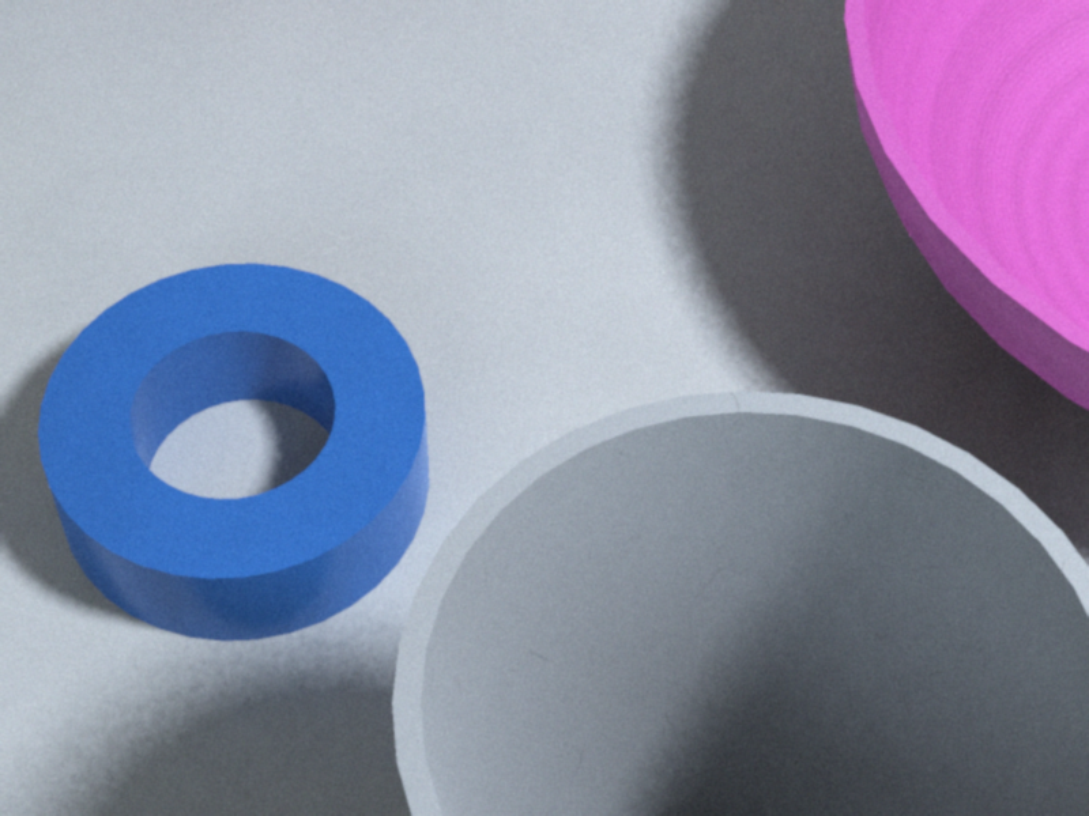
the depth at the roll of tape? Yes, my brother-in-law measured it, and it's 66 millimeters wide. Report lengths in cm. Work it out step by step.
True span ≈ 6.6 cm (your figure)
Edge pixels: (57, 510), (423, 392)
Span in pixels = sqrt((423 - 57)^2 + (510 - 392)^2) = 385 px
Focal length ≈ 2150 px
Distance from the camera = focal length * true span / span in pixels = 2150 * 6.6 / 385 = 36.9 cm
